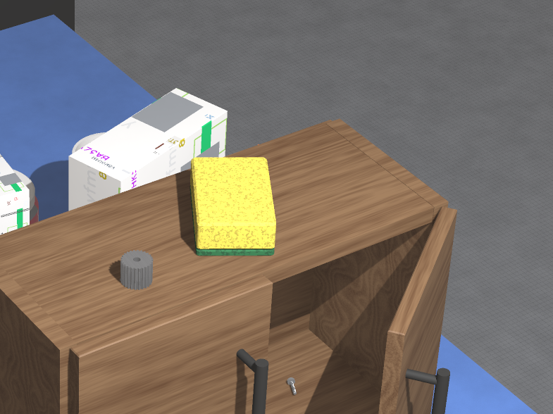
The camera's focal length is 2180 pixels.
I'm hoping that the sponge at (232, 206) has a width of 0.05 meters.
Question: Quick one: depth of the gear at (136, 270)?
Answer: About 1.76 meters

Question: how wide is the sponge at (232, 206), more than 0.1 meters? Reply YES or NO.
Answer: NO

